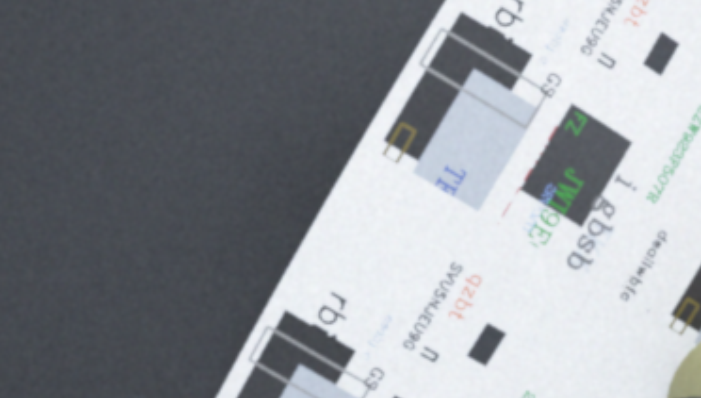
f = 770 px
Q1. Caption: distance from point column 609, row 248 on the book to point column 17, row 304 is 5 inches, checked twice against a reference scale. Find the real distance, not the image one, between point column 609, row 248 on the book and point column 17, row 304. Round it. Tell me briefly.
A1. 5 inches, as you mentioned.

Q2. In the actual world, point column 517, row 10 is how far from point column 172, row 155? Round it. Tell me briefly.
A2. I get 3 inches.

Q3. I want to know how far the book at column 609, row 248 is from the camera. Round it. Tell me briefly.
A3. Depth: 5 inches.

